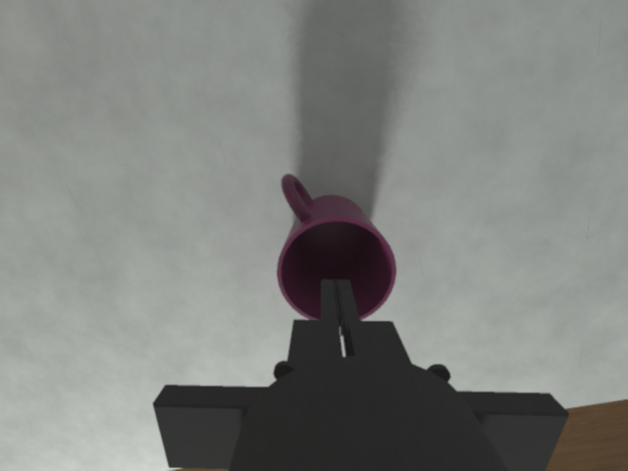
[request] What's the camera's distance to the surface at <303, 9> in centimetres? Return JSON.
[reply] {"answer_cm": 21.9}
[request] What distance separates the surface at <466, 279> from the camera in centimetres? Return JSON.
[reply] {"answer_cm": 29.3}
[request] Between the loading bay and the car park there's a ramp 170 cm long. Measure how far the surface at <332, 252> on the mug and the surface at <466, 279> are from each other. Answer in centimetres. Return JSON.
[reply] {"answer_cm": 16.6}
